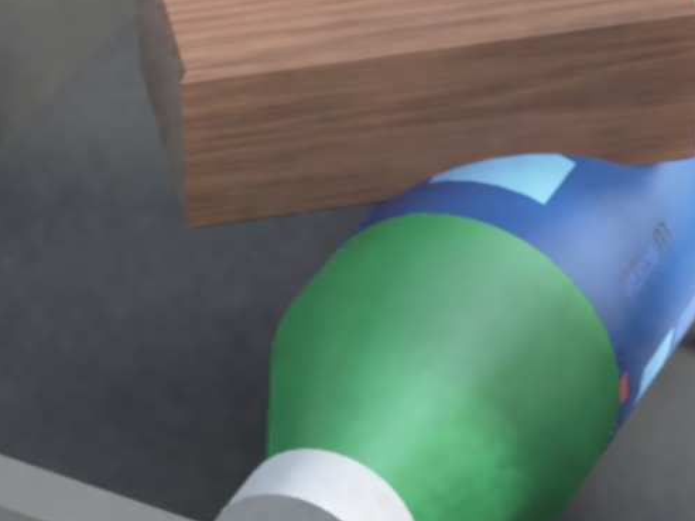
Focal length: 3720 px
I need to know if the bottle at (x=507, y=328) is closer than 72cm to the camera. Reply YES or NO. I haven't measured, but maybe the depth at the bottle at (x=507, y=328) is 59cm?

YES

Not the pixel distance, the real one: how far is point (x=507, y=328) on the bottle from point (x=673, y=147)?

5.7cm

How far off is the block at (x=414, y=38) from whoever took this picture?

59.6cm

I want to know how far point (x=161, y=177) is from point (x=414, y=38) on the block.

11.6cm

